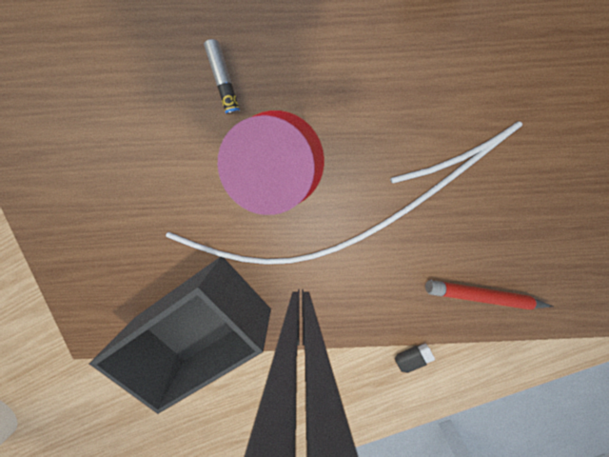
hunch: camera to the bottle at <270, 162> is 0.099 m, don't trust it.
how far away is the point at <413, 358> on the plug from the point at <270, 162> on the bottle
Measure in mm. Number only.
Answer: 266
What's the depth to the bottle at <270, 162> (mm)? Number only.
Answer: 71
